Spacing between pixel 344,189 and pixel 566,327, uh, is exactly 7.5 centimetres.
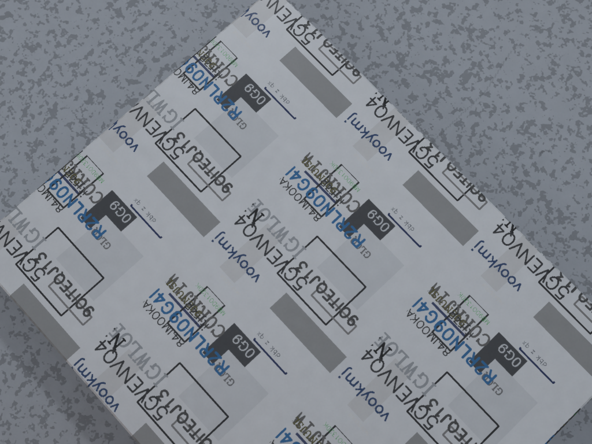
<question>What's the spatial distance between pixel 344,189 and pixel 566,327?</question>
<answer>7.5 centimetres</answer>
